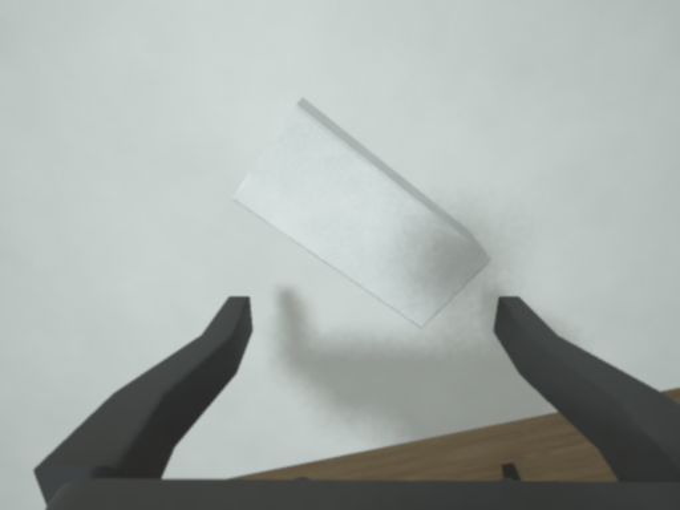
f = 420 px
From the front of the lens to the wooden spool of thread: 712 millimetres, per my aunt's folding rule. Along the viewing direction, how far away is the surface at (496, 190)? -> 170 millimetres
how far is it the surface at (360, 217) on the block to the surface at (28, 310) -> 162 millimetres
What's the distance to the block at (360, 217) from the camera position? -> 142 millimetres
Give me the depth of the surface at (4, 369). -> 205 millimetres
